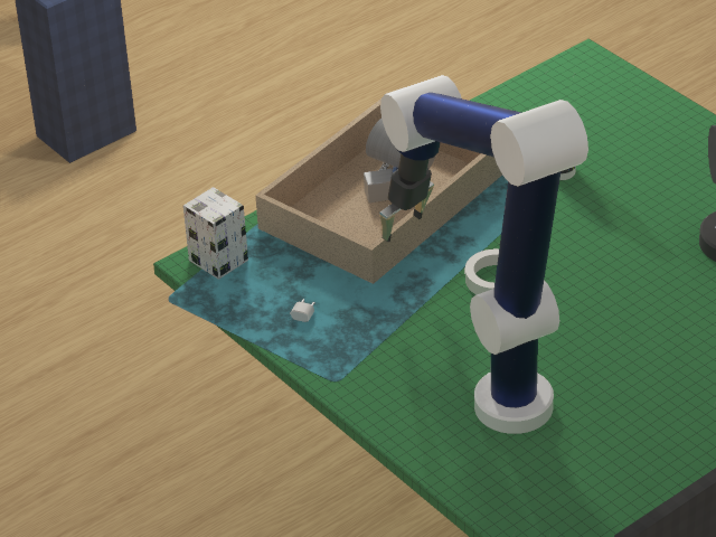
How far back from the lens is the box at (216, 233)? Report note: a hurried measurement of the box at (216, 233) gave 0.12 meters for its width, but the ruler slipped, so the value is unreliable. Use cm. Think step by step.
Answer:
Real size ≈ 10.1 cm
Opposite edges: (187, 236), (245, 229)
Apparent size = √((245 - 187)² + (236 - 229)²) = 58 px
Focal length ≈ 2250 px
Distance = focal length · real size / apparent size = 2250 · 10.1 / 58 = 391.8 cm
